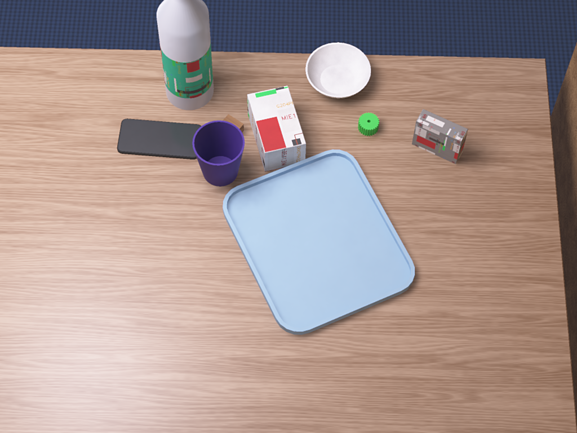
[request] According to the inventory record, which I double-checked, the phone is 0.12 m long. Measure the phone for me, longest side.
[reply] 0.12 m
